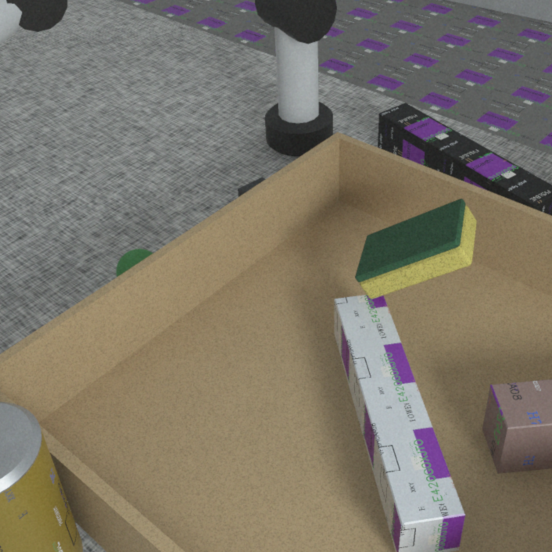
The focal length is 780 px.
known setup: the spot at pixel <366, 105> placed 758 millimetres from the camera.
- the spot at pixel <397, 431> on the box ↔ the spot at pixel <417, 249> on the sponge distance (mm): 112
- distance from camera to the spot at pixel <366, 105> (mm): 758
